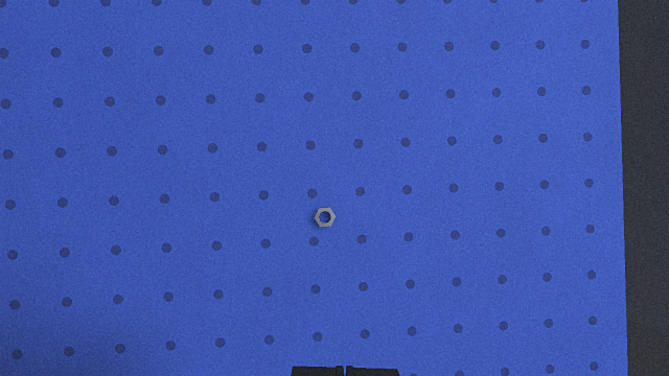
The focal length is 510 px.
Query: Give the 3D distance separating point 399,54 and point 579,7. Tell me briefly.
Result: Going straight from point 399,54 to point 579,7 covers 17 centimeters.
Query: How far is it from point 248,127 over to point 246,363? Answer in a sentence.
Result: A string stretched from point 248,127 to point 246,363 would measure 20.3 centimeters.
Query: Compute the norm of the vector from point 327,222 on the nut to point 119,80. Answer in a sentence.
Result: The vector from point 327,222 on the nut to point 119,80 has a length of 21.2 centimeters.
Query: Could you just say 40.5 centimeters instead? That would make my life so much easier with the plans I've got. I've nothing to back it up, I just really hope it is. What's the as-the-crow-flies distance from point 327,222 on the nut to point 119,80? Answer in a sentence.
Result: The Euclidean distance from point 327,222 on the nut to point 119,80 measures 21.2 centimeters.
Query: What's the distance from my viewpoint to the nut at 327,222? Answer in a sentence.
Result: The range from the camera to the nut at 327,222 is 43.1 centimeters.
